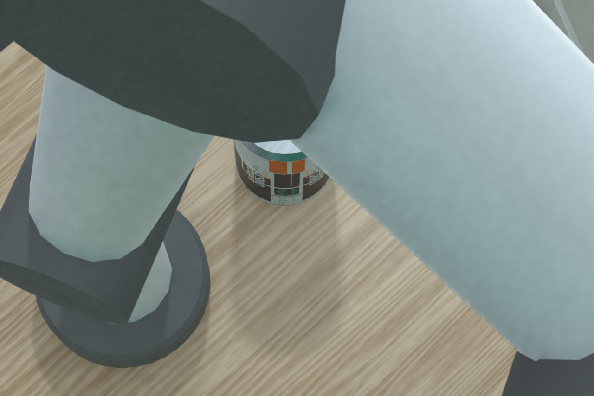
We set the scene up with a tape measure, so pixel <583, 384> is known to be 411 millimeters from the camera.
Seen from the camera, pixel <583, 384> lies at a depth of 411 millimeters.
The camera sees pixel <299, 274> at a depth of 1133 millimeters.
